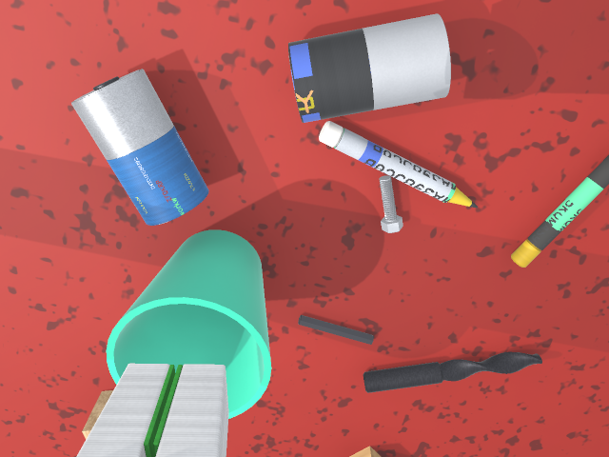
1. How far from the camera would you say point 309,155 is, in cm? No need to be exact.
24 centimetres
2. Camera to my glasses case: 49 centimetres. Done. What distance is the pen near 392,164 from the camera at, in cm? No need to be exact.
23 centimetres
